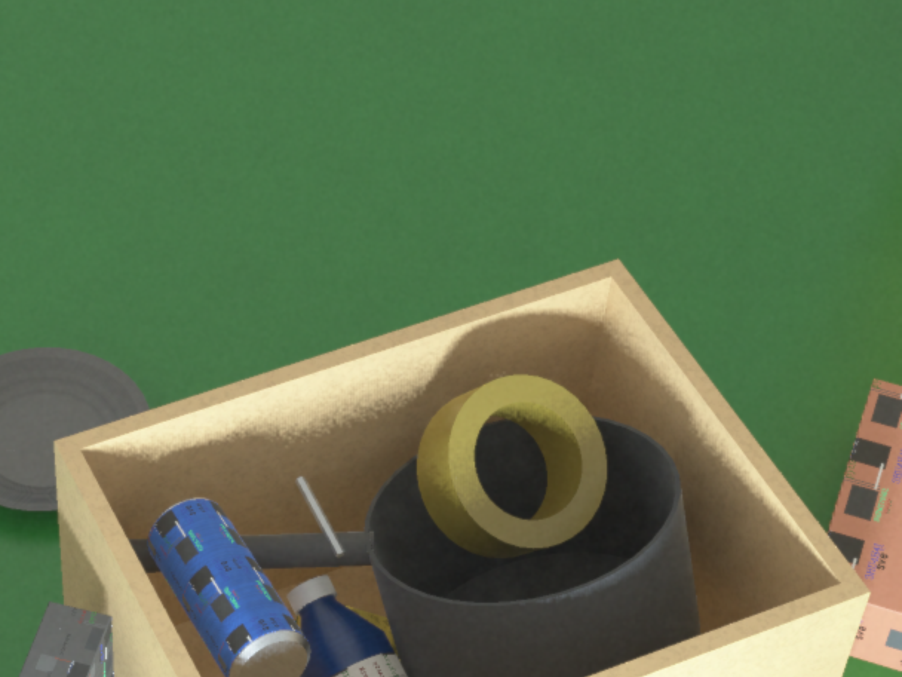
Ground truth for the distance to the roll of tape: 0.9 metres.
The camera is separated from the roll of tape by 0.9 metres.
